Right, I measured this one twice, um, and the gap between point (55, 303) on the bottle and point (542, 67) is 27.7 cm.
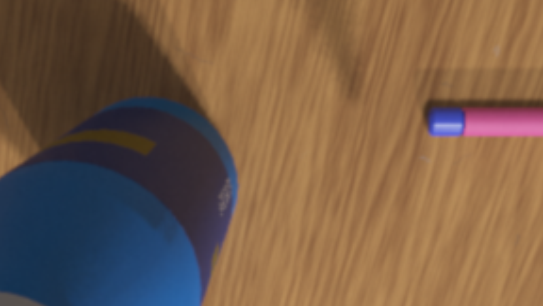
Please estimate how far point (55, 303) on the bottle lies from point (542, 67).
27.7 cm
